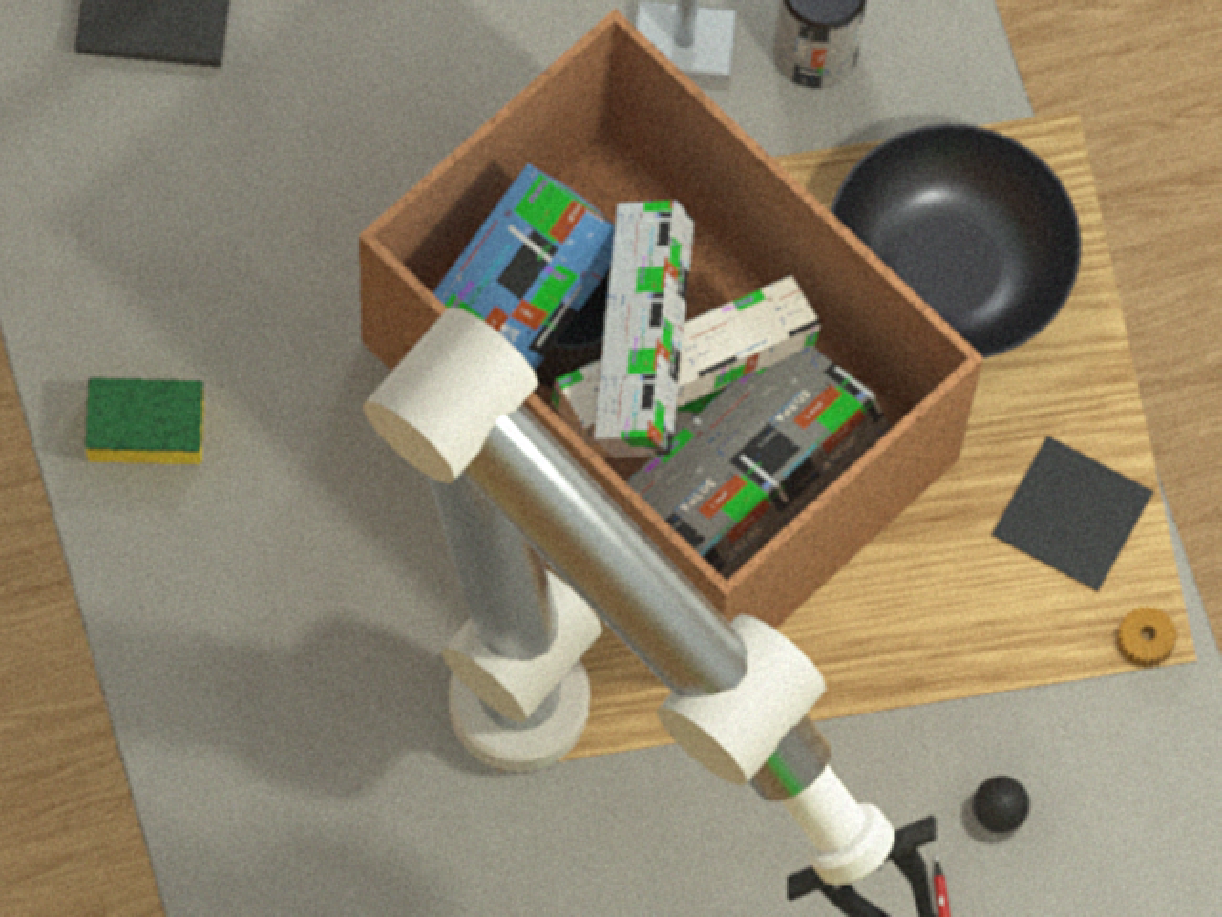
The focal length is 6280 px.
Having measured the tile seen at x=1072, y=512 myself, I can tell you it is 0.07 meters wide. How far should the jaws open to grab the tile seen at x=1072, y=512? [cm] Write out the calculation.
Actual size = 7.0 cm (from the question)
There's nothing to calculate: the width is 7.0 cm.
